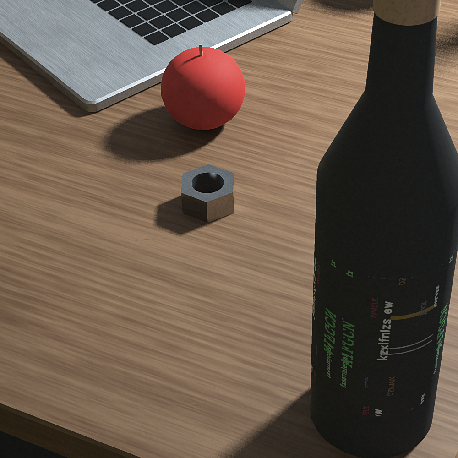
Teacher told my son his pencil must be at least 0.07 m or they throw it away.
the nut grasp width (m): 0.039
